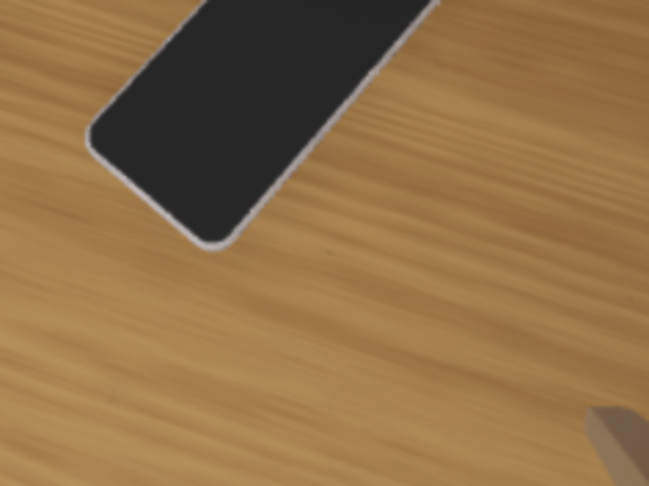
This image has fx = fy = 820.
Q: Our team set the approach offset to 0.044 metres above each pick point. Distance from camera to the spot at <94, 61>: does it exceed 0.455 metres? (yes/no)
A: no
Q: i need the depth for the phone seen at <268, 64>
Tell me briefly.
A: Approximately 0.319 metres.
